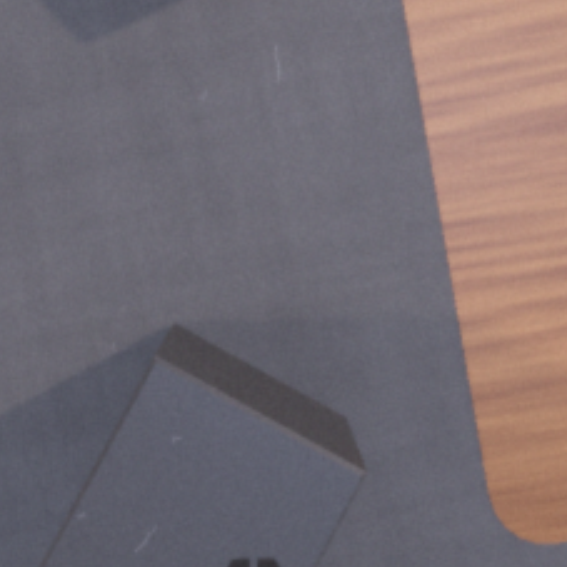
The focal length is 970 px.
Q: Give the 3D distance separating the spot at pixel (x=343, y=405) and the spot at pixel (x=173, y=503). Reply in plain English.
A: Close to 5.9 cm.
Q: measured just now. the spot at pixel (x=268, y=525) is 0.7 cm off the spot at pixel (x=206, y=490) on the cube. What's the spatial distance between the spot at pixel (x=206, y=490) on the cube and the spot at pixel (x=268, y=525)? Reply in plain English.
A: Straight line: 0.7 cm.
